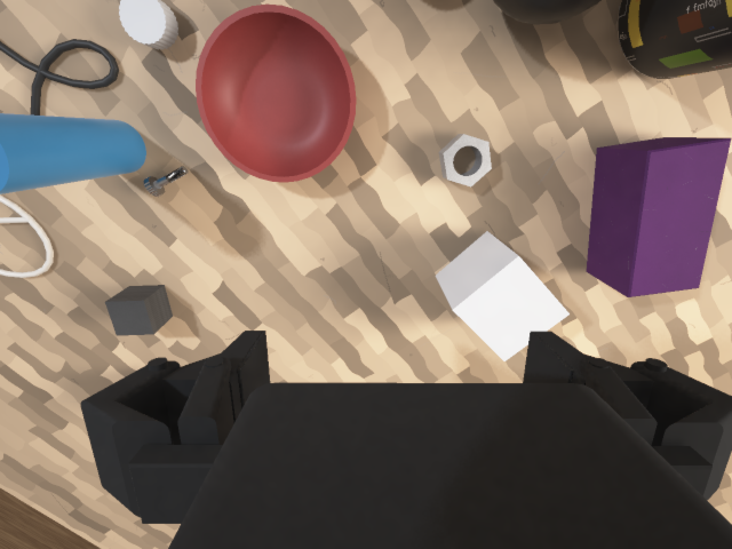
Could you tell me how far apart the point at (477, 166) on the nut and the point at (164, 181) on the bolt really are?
approximately 185 millimeters
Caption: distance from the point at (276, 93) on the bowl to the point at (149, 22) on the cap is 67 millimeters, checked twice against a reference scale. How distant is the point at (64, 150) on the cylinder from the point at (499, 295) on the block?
approximately 218 millimeters
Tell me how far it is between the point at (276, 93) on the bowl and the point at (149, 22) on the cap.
67 millimeters
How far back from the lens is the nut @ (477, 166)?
approximately 208 millimeters
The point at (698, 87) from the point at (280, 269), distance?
approximately 270 millimeters
